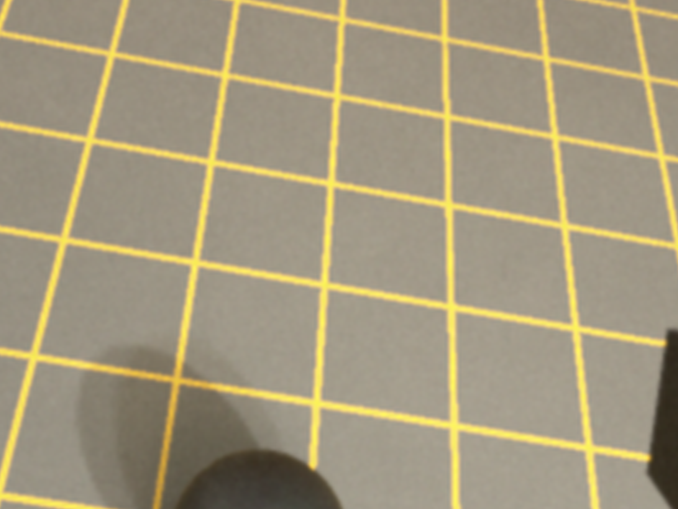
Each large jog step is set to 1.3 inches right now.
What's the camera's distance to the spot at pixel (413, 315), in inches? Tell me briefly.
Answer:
Looks like 12.8 inches.
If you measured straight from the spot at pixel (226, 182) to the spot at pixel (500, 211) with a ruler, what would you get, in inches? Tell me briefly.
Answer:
Around 3.6 inches.
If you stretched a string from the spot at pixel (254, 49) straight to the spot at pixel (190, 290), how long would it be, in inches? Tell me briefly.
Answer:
Straight line: 4.2 inches.
